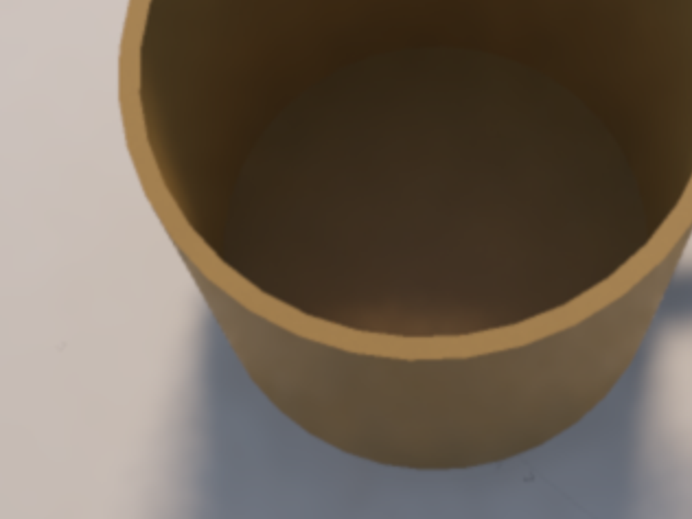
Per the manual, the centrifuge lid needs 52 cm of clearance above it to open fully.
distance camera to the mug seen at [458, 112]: 29.7 cm
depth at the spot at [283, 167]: 29.6 cm
